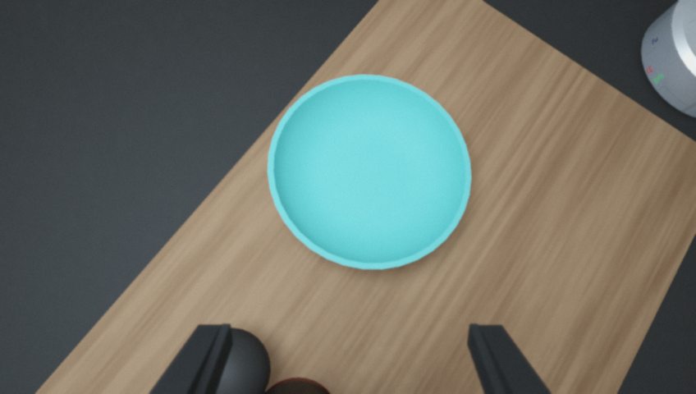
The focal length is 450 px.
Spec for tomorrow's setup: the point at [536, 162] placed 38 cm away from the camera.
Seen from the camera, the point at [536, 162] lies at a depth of 28 cm.
